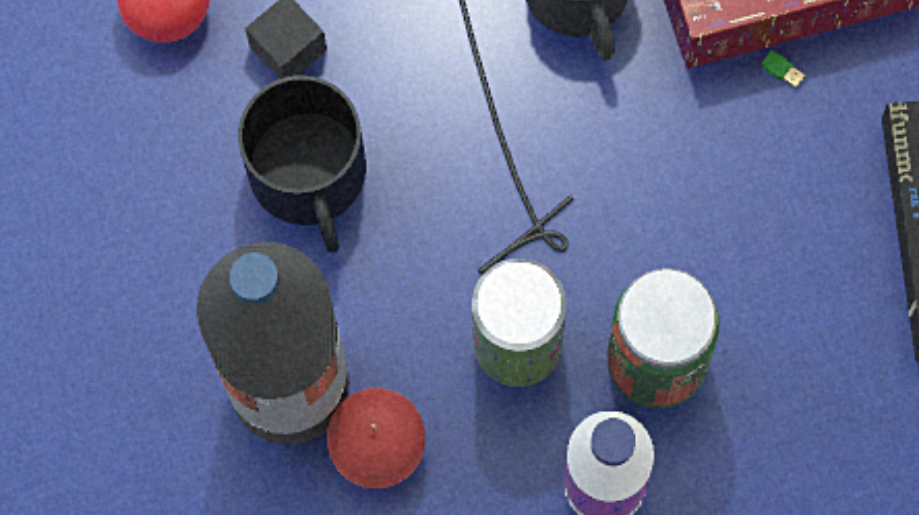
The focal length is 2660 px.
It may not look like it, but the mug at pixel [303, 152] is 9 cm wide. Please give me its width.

9 cm wide.

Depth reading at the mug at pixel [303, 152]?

182 cm.

